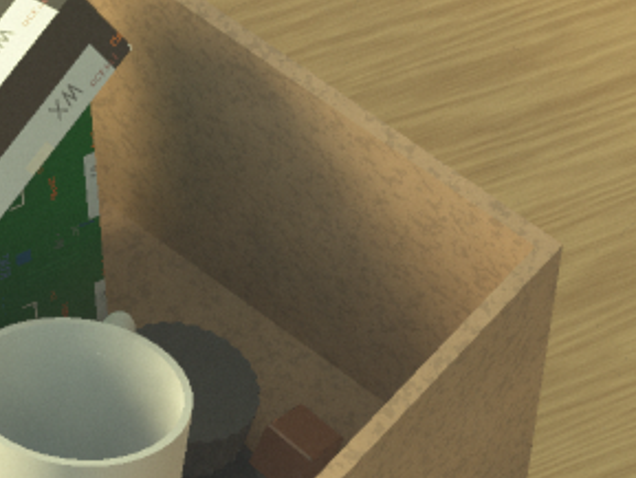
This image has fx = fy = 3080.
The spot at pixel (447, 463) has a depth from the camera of 106.2 cm.
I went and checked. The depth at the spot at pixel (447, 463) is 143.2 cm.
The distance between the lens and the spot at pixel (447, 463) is 143.2 cm.
